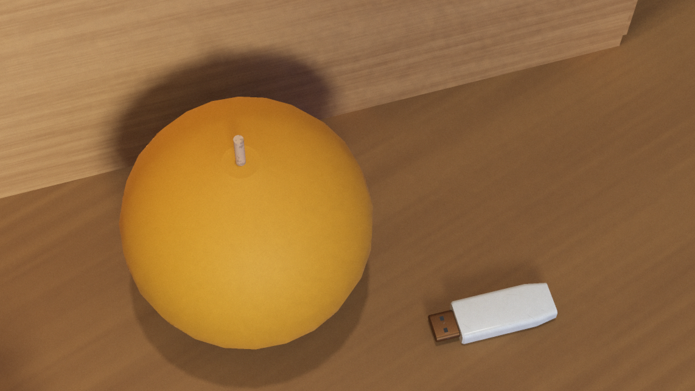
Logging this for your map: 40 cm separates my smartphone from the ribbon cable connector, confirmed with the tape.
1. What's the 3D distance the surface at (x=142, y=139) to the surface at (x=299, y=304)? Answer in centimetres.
8.6
